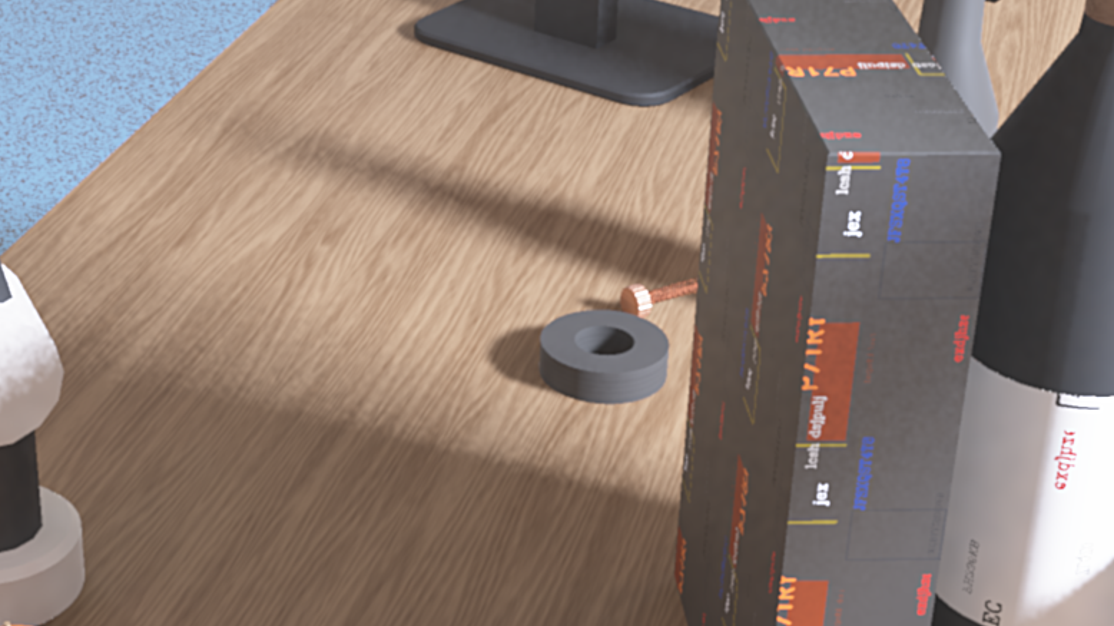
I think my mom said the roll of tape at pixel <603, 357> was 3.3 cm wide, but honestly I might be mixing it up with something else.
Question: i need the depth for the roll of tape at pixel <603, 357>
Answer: 112.1 cm

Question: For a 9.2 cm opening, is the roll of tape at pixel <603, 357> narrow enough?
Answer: yes

